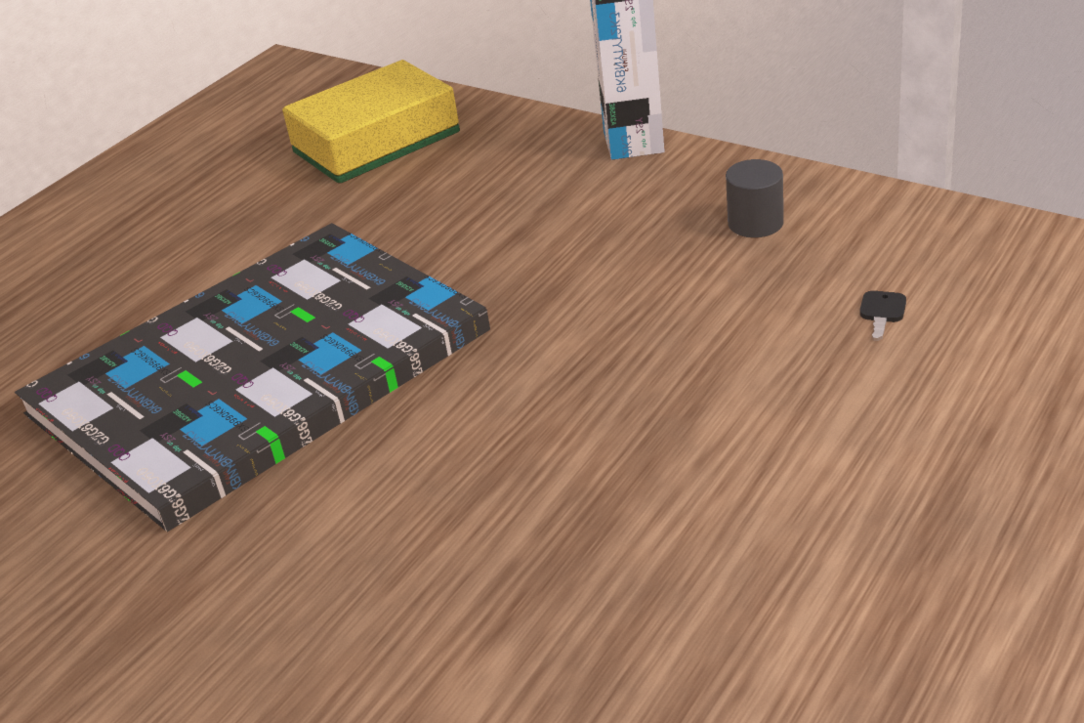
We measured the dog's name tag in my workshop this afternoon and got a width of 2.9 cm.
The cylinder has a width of 3.8 cm.
